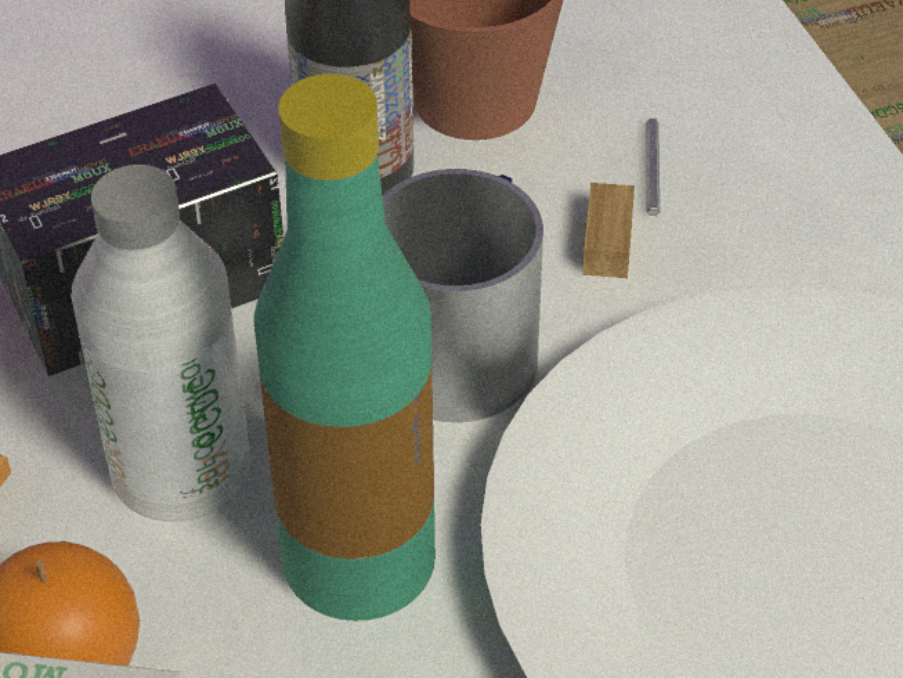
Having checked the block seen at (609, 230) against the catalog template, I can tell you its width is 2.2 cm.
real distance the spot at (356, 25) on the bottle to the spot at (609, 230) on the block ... 16.4 cm
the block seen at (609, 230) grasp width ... 2.2 cm
